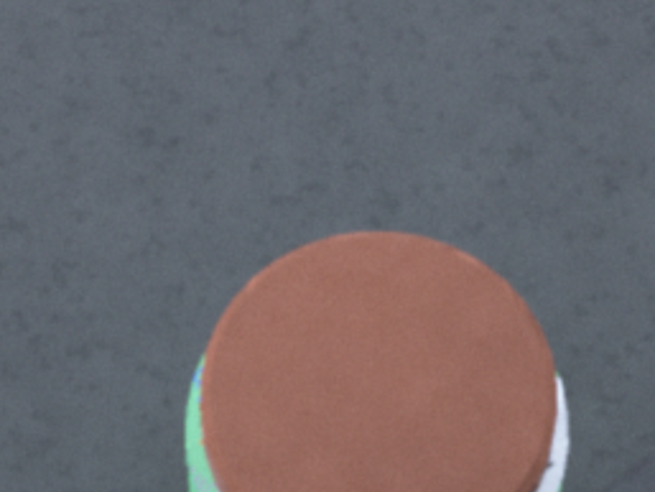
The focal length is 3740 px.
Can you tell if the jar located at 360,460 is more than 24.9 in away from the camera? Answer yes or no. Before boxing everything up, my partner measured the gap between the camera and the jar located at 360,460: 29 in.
yes
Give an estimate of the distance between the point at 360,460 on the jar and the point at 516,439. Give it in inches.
1.2 in
